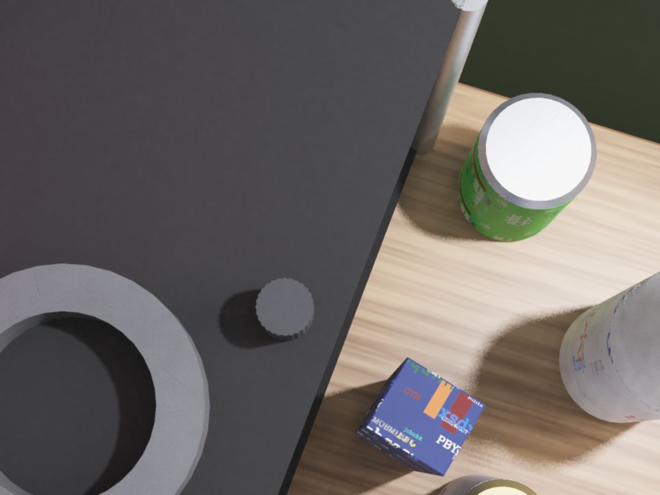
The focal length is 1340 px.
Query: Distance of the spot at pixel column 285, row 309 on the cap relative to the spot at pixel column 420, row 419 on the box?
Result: 132 mm
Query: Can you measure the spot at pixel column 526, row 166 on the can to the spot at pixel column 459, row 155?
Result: 129 mm
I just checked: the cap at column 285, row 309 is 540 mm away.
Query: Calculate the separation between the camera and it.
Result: 540 mm
